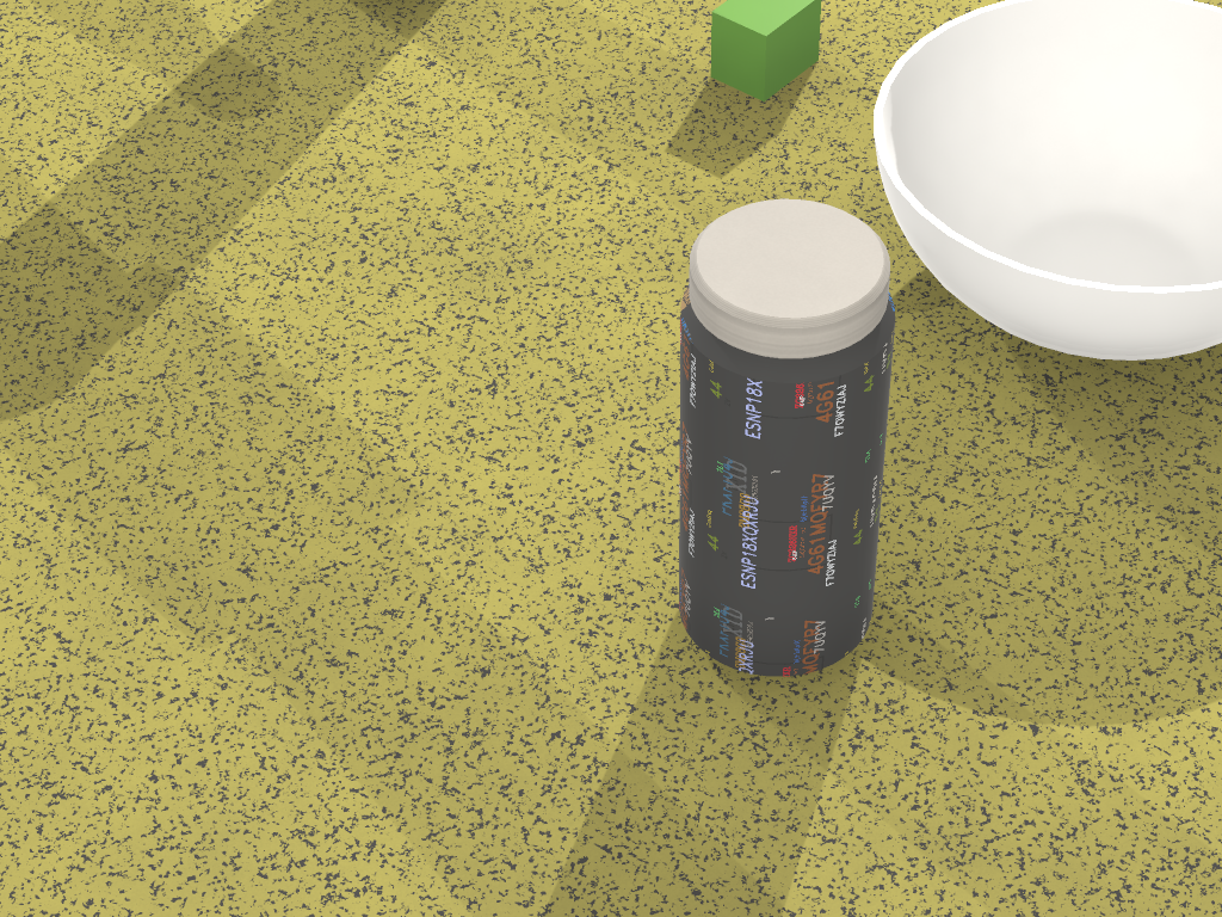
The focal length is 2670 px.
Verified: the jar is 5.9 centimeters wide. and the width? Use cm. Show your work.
True span = 5.9 cm (as stated)
No estimate is needed, so the answer is 5.9 cm.
